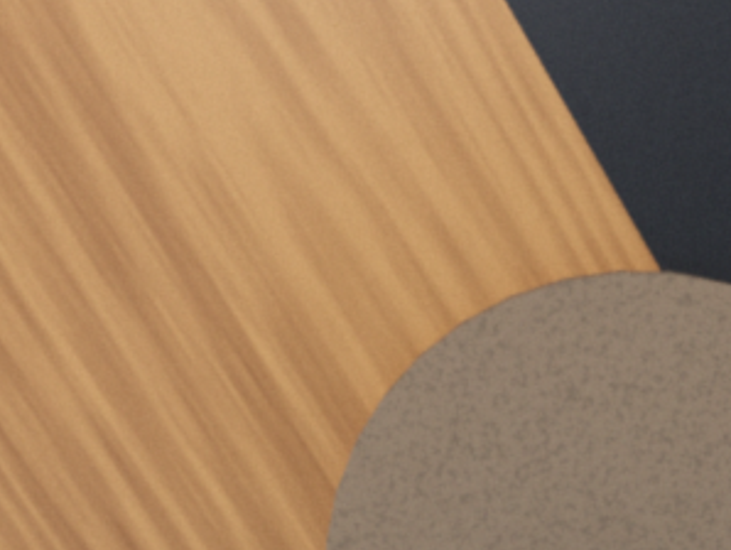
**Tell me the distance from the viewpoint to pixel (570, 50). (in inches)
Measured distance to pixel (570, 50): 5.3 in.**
5.3

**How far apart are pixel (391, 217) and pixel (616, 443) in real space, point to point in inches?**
1.5

